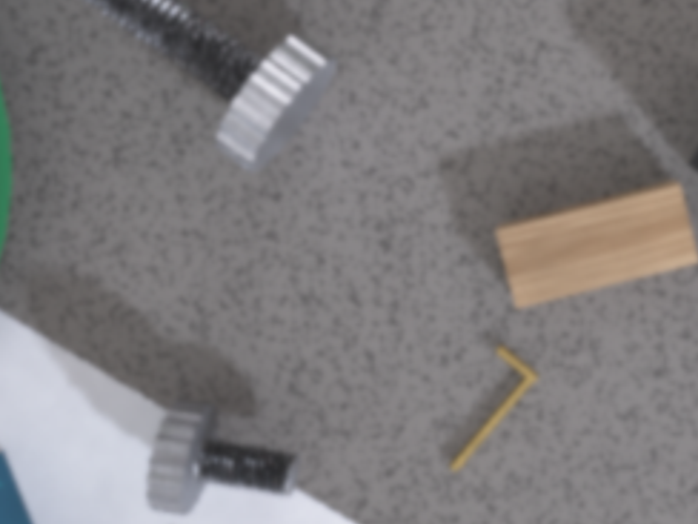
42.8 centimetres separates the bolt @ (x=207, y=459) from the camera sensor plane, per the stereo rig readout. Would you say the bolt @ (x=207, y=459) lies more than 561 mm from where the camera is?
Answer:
No.
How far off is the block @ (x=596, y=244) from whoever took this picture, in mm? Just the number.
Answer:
398
